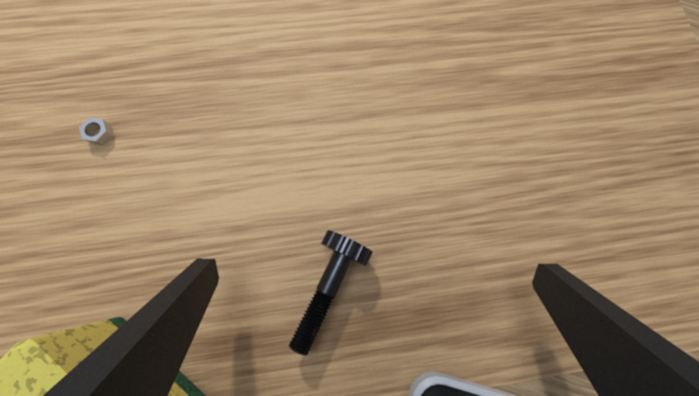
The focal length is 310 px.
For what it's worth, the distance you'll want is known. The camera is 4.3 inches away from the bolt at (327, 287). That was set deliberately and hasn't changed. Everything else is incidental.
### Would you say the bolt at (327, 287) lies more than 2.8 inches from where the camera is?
Yes.

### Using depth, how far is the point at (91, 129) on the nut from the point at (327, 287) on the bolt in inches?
4.7

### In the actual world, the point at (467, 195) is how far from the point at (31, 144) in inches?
7.3

